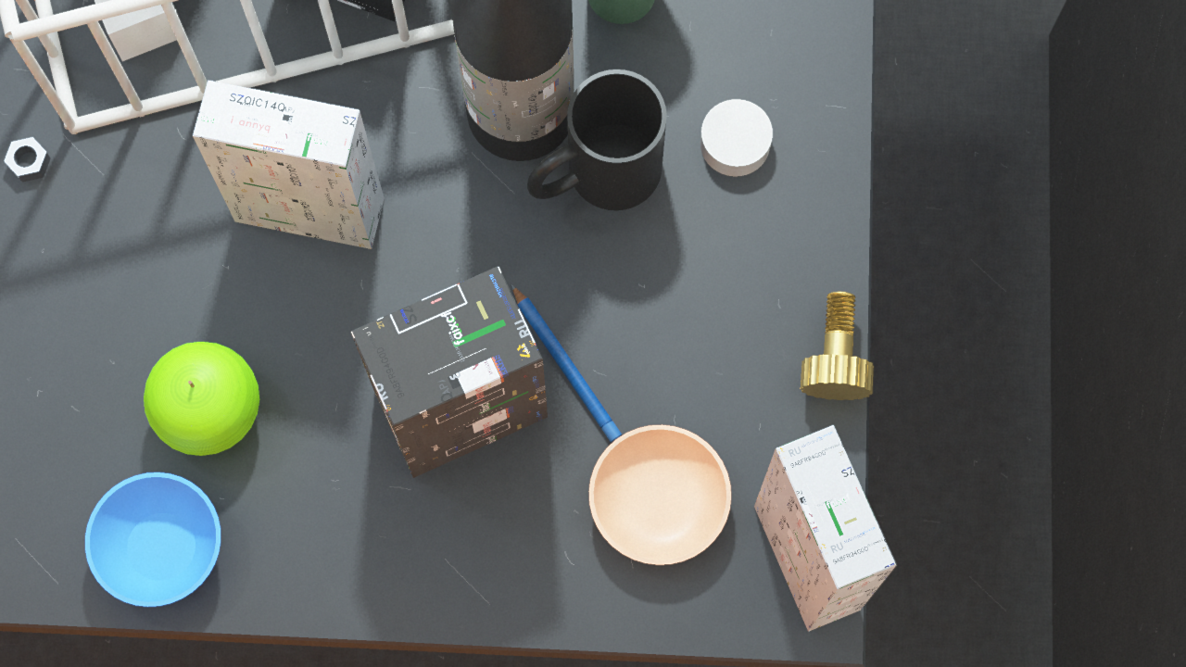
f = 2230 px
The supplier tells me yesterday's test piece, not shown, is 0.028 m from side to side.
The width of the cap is 0.05 m.
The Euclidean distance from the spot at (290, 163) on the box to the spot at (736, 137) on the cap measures 0.33 m.
